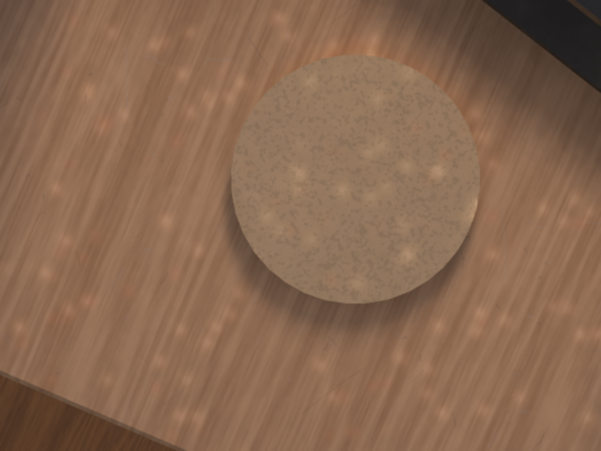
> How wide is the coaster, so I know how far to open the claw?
97 millimeters
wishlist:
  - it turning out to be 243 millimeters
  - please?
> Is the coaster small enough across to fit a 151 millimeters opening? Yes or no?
Yes
